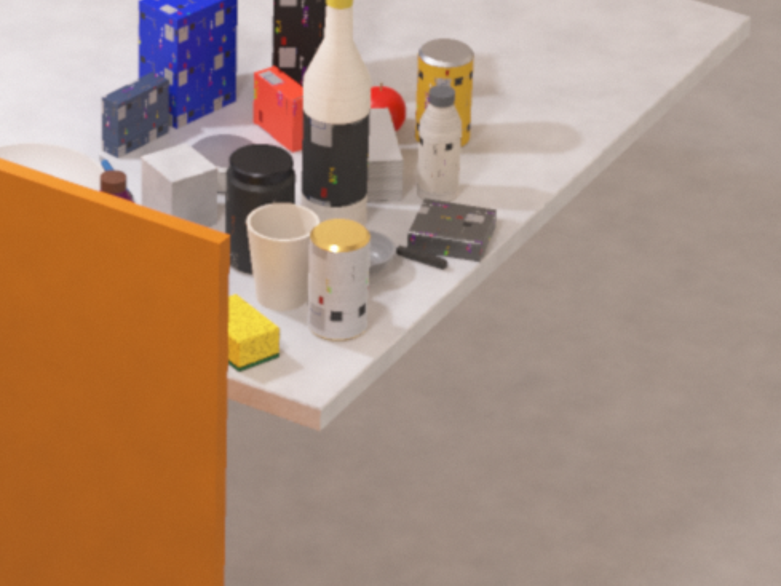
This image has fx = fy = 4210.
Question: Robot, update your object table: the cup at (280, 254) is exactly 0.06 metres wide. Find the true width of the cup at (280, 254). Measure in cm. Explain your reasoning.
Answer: Real span ~ 6.0 cm (given)
So the width is 6.0 cm.
